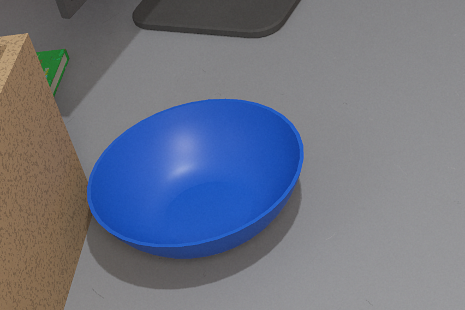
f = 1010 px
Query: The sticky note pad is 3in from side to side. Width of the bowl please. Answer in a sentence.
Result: I'd say 6.5in.
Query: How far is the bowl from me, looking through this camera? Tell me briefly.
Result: Maybe 32.5in.
